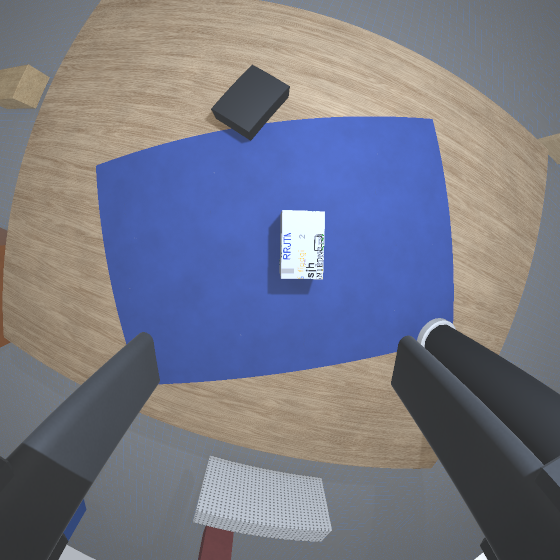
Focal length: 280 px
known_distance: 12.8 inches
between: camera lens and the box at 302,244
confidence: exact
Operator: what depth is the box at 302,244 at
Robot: 12.8 inches.
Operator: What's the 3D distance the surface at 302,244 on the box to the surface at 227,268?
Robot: ~4.7 inches.
